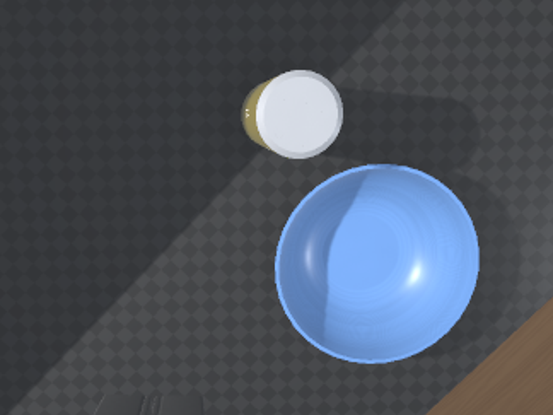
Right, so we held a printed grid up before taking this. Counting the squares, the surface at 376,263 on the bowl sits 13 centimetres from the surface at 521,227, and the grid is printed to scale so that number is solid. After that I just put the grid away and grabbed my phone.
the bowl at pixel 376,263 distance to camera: 54 centimetres.
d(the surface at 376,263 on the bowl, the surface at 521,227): 13 centimetres.
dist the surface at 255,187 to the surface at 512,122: 22 centimetres.
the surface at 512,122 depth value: 54 centimetres.
